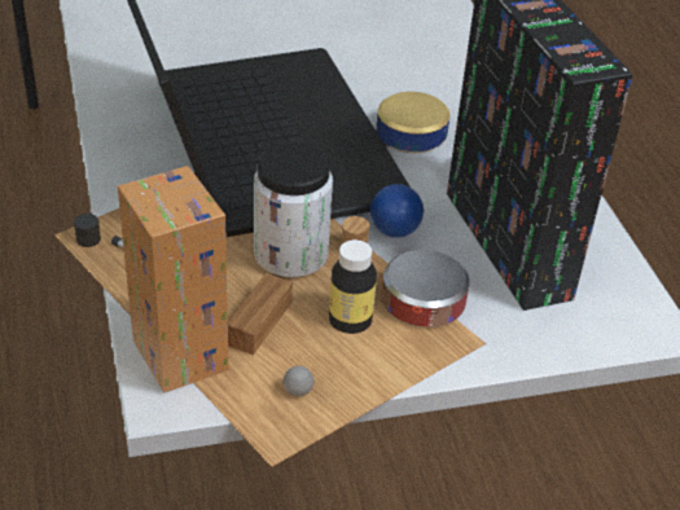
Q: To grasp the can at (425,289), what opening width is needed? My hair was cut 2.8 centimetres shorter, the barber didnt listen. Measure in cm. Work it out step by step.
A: Distance from the camera ≈ 113.4 cm
Opposite edges: (382, 282), (467, 294)
Size in pixels = √((467 - 382)² + (294 - 282)²) = 86 px
Focal length ≈ 1160 px
Actual size = distance from the camera × size in pixels / focal length = 113.4 × 86 / 1160 = 8.4 cm
